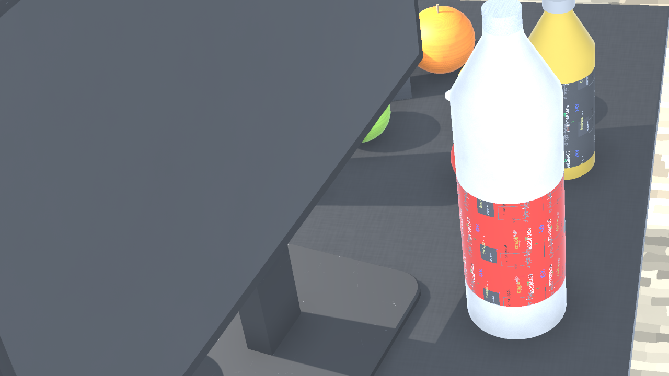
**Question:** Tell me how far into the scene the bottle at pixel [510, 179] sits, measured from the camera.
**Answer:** 40.4 in.

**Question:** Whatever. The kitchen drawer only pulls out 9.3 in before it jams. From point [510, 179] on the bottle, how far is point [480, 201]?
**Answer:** 1.5 in.

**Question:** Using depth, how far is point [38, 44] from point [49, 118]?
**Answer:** 1.9 in.

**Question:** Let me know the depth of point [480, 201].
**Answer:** 41.4 in.

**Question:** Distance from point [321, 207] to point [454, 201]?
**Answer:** 5.2 in.

